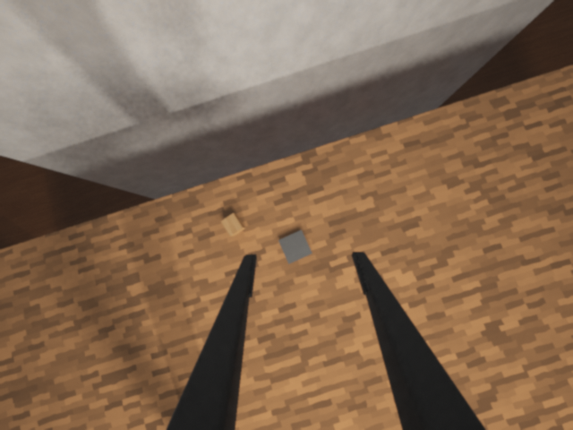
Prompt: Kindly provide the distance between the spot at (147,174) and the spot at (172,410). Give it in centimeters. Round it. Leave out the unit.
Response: 93

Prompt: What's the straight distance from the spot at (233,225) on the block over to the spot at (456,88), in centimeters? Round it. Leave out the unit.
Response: 141

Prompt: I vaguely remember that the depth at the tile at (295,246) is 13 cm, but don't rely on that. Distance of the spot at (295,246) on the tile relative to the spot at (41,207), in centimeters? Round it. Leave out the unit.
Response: 185

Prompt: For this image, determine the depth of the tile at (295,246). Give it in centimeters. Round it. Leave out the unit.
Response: 41

